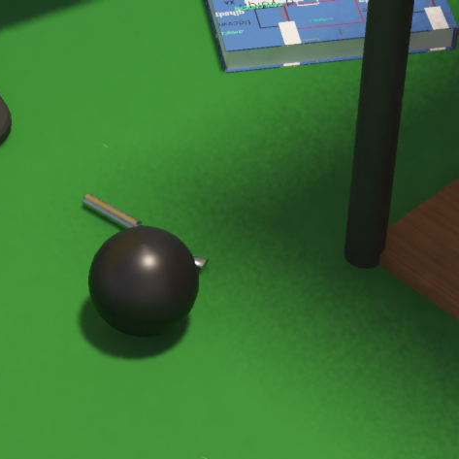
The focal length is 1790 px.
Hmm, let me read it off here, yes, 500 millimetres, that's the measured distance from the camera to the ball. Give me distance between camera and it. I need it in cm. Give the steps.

Depth = 50.0 cm (given)
There's nothing to calculate: the depth is 50.0 cm.
